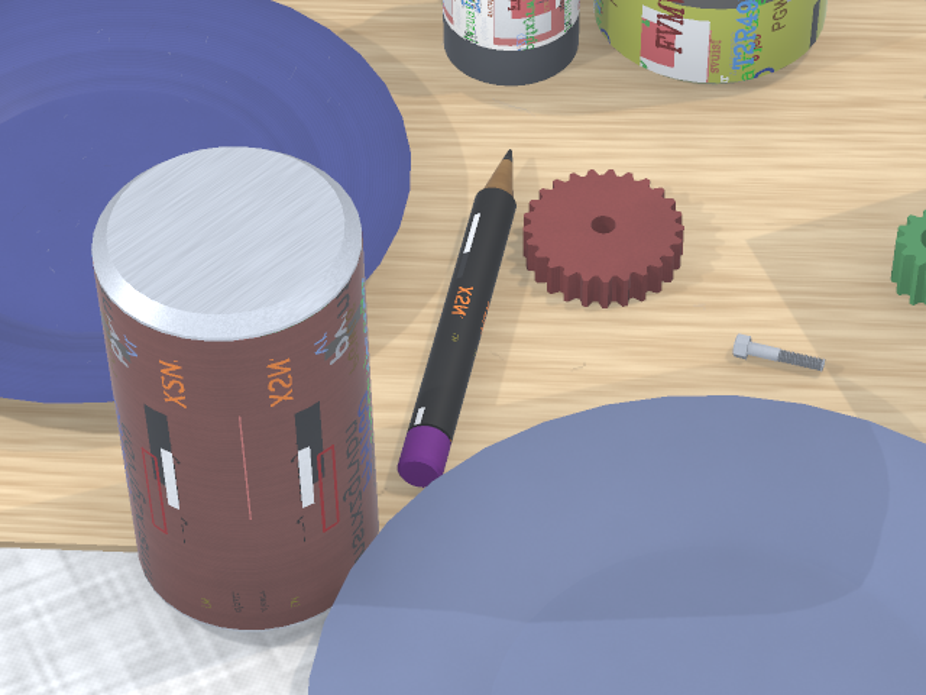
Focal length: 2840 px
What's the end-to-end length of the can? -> The span of the can along its longest direction is 132 mm.
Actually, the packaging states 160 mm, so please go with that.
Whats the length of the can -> Along its longest axis, the can measures 160 mm.
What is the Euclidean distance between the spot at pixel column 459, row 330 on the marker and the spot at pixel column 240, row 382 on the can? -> The Euclidean distance from the spot at pixel column 459, row 330 on the marker to the spot at pixel column 240, row 382 on the can measures 174 mm.
